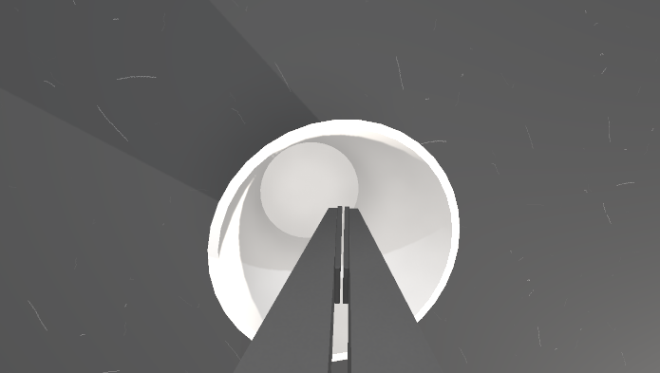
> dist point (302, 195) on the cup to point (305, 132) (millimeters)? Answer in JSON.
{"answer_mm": 88}
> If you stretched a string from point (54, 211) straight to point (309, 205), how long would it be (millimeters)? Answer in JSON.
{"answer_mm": 124}
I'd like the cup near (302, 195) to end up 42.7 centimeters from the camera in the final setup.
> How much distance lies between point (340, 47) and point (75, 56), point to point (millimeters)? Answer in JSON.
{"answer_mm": 124}
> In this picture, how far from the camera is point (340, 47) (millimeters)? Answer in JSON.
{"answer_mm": 177}
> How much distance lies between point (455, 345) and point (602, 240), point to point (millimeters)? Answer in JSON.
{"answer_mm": 137}
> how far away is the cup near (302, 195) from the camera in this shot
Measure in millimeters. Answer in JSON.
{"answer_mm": 188}
